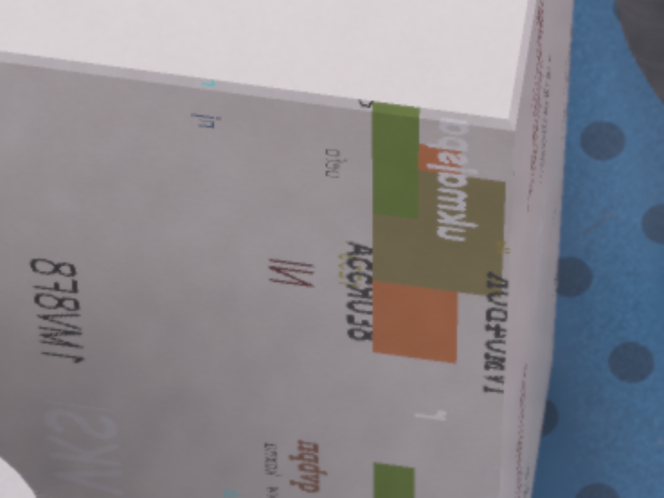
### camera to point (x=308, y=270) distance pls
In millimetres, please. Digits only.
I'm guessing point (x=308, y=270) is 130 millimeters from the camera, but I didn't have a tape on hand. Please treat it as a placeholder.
613

